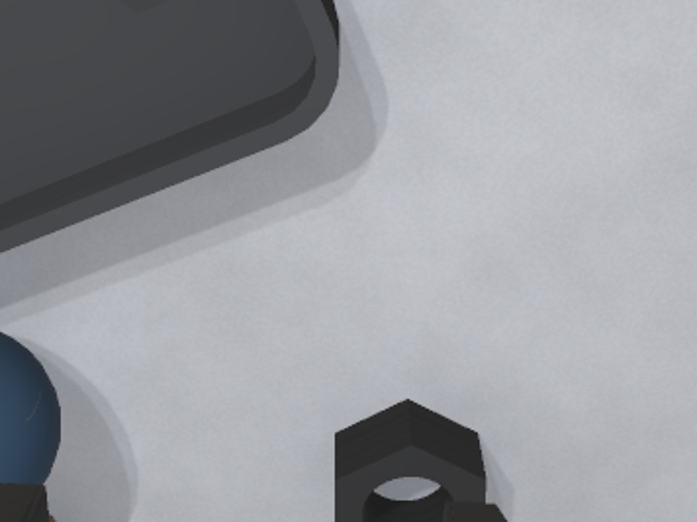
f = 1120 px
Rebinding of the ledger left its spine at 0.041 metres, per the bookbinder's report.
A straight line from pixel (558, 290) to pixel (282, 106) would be 0.073 metres long.
